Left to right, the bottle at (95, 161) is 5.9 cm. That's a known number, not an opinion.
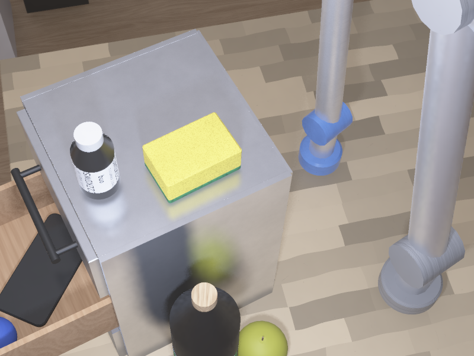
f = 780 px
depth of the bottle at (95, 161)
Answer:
The camera is 108.3 cm from the bottle at (95, 161).
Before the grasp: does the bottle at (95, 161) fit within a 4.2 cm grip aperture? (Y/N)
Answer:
N.
